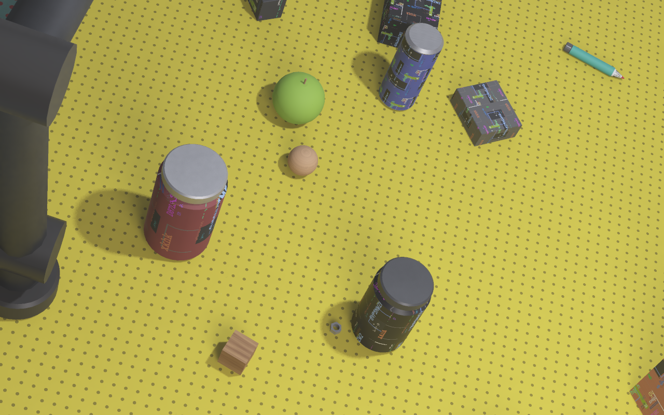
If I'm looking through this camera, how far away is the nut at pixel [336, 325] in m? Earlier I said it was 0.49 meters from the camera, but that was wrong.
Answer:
About 1.62 meters from the camera.
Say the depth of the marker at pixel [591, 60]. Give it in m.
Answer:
Maybe 1.96 meters.
